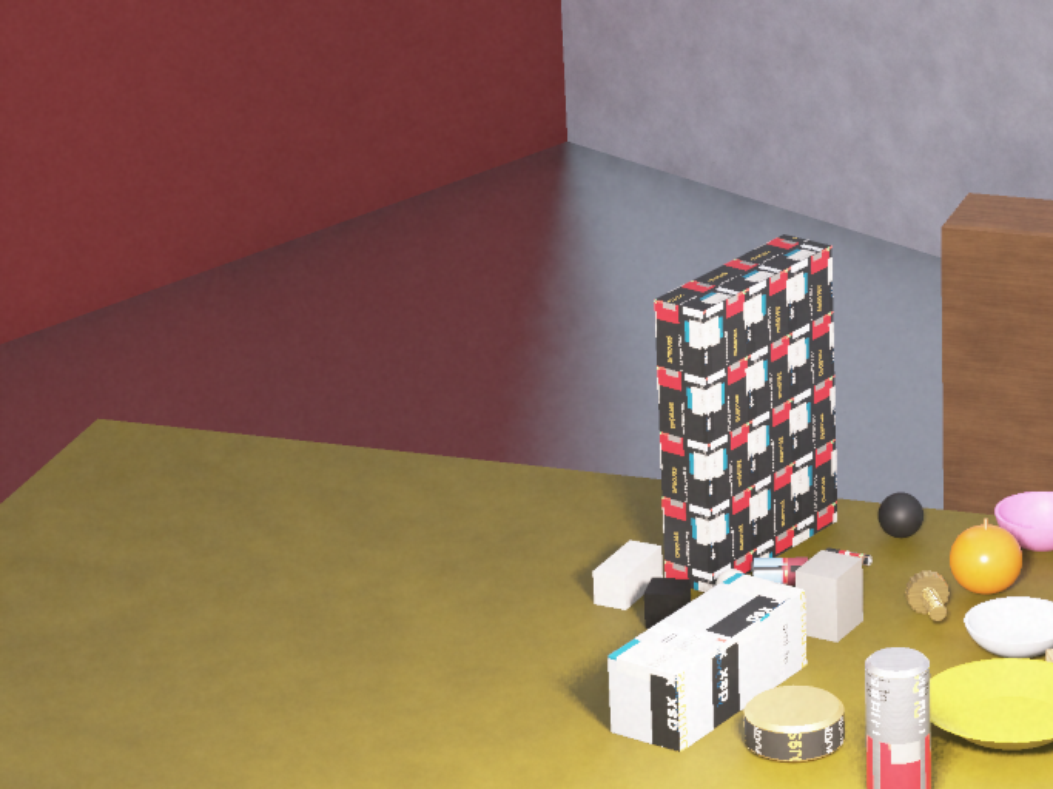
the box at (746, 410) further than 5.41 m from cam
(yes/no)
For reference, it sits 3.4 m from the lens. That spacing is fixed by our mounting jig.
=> No.
